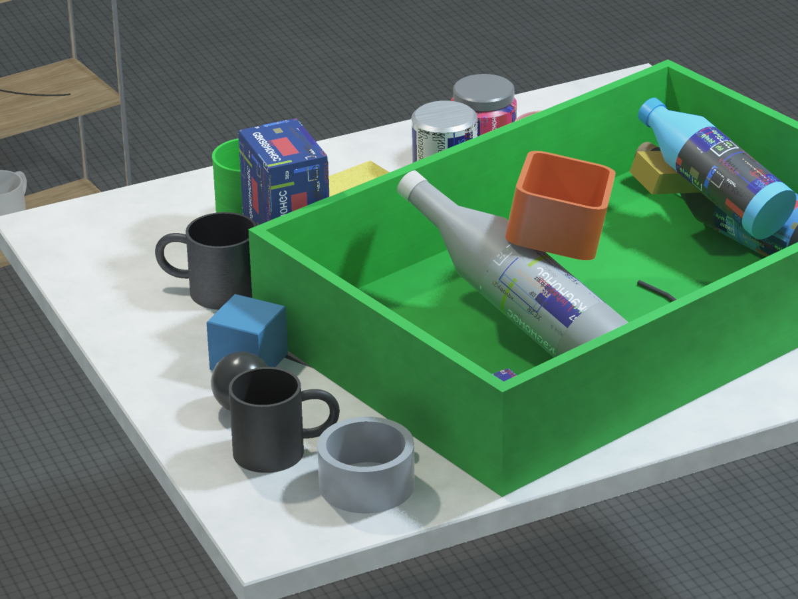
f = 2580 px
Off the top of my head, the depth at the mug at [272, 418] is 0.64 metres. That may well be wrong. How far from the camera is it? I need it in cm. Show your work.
Actual size ~ 10.6 cm
Edges: (231, 422), (338, 415)
Size in pixels = sqrt((338 - 231)**2 + (422 - 415)**2) = 107 px
Distance = focal length * actual size / size in pixels = 2580 * 10.6 / 107 = 255.6 cm
